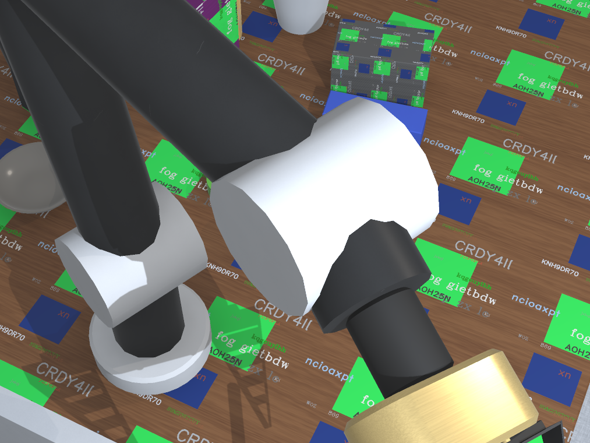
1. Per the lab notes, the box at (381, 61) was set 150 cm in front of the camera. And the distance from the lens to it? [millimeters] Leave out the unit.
1500
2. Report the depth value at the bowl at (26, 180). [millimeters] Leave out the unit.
1468
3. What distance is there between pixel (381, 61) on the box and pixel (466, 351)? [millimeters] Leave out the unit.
477
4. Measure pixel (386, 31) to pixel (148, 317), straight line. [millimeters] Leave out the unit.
646
